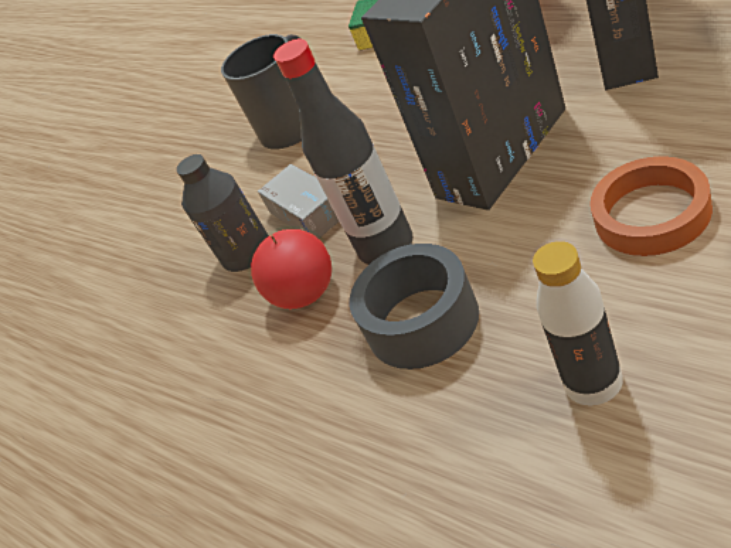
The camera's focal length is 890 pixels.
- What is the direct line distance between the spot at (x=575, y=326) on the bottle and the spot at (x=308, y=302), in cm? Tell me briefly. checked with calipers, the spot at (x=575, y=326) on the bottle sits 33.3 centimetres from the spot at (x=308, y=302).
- It's 33.3 cm, as stated.
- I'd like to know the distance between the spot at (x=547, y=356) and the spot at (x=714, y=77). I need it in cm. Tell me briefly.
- I get 39.8 cm.
